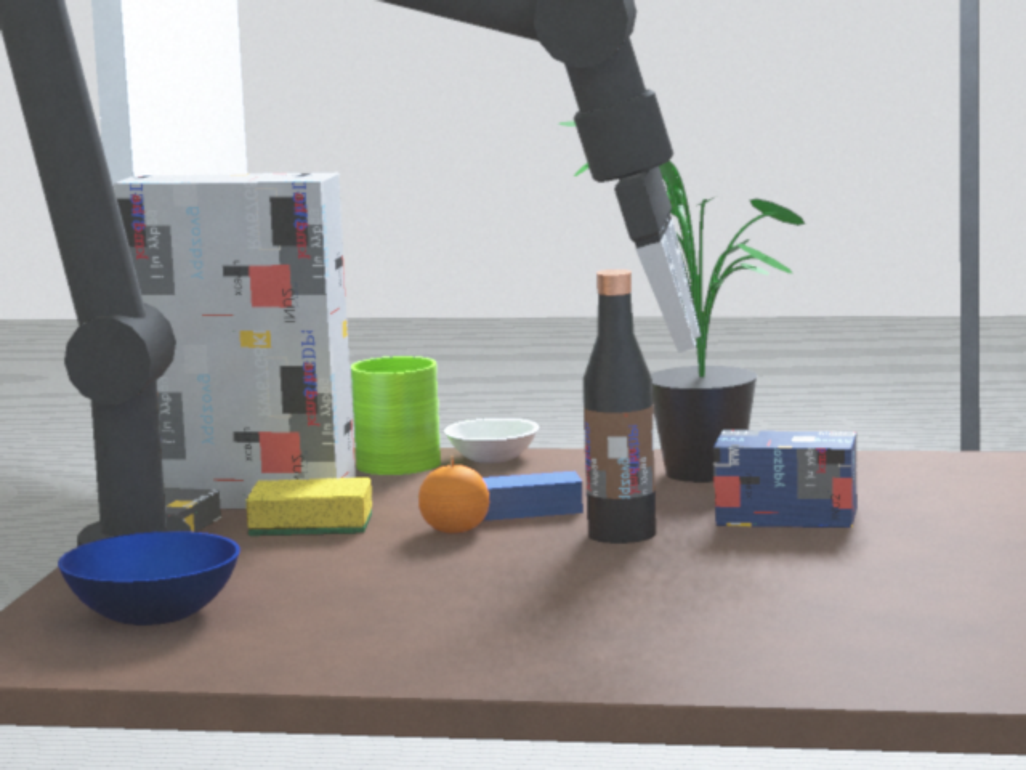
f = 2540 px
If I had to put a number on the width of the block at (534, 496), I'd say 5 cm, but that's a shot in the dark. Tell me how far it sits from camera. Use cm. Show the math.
True size ~ 3.6 cm
Edges: (530, 476), (533, 516)
Size in pixels = sqrt((533 - 530)**2 + (516 - 476)**2) = 40 px
Depth = focal length * true size / size in pixels = 2540 * 3.6 / 40 = 228.6 cm
